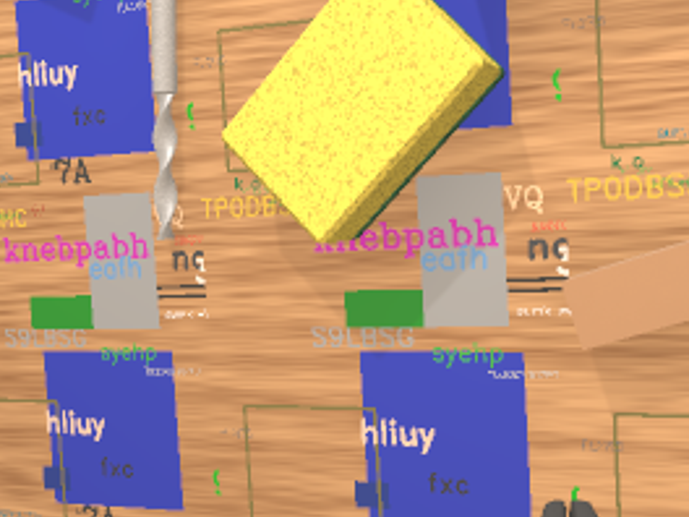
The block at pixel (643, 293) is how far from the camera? about 11.4 in
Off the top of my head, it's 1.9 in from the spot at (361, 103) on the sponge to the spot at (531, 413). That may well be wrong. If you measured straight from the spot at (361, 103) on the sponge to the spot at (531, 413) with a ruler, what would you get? about 5.2 in
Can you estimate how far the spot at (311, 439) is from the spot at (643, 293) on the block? about 6 in
